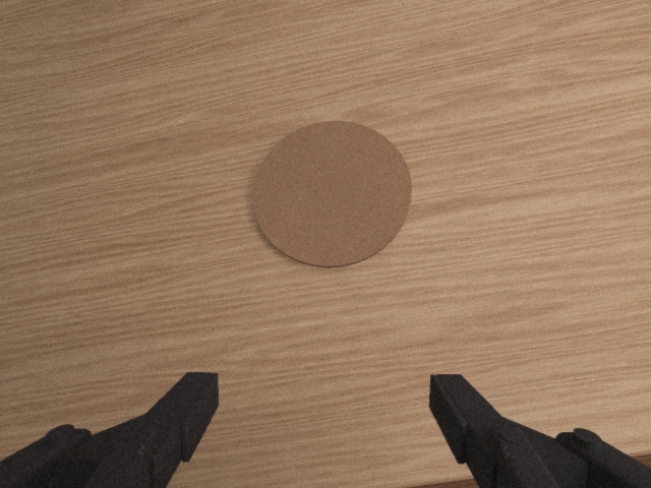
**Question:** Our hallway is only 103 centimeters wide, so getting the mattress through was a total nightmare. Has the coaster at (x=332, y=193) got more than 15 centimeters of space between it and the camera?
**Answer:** Yes

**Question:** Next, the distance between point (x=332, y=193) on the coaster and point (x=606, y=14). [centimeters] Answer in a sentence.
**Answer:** My estimate is 24 centimeters.

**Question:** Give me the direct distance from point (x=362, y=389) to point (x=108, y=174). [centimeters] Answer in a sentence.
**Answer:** It comes to 23 centimeters.

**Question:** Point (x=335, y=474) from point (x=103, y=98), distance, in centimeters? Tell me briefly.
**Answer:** About 31 centimeters.

